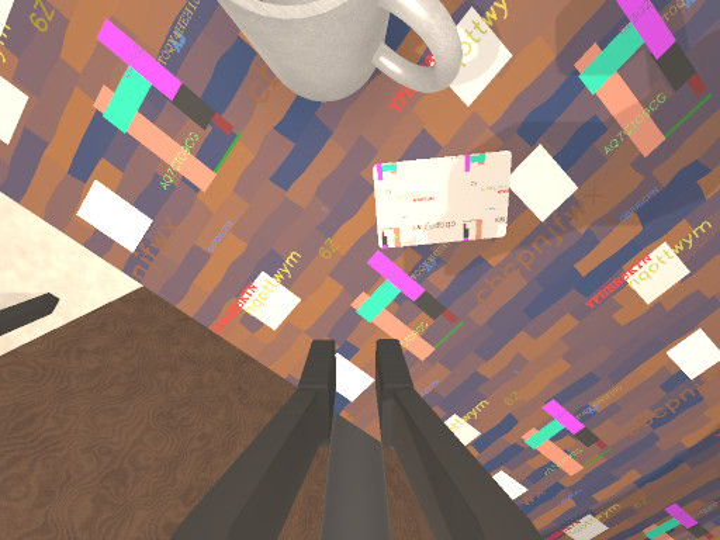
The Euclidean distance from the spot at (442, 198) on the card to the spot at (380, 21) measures 10 cm.
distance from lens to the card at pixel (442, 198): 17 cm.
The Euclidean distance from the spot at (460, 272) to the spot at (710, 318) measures 19 cm.
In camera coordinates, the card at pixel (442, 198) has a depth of 17 cm.
